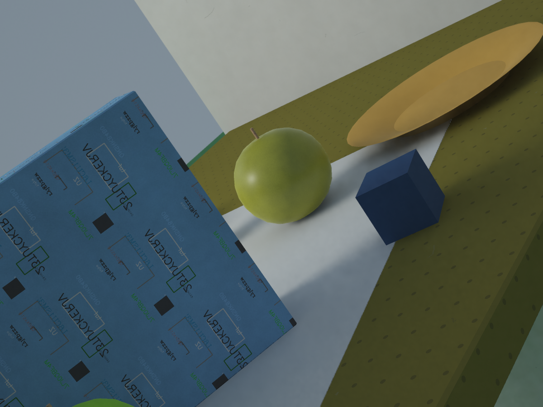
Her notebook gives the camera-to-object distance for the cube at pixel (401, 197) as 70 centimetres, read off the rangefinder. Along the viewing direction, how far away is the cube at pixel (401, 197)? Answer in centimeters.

70 centimetres.

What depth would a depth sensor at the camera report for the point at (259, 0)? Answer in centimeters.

154 centimetres.

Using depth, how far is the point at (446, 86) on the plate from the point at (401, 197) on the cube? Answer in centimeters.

38 centimetres.

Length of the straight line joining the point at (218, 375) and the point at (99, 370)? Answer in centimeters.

9 centimetres.

